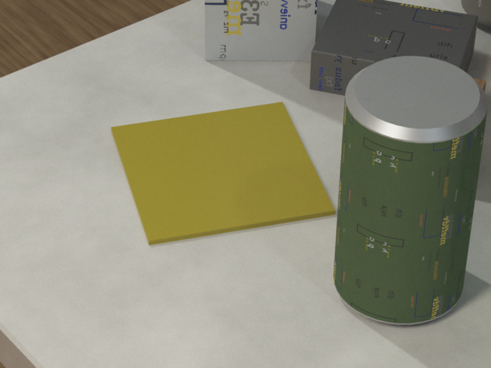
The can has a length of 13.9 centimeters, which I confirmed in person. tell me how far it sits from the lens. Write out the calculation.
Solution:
Real size = 13.9 cm (from the question)
Opposite edges: (391, 324), (421, 56)
Apparent size = sqrt((421 - 391)^2 + (324 - 56)^2) = 270 px
Focal length: about 1550 px
Distance = focal length * real size / apparent size = 1550 * 13.9 / 270 = 79.8 cm
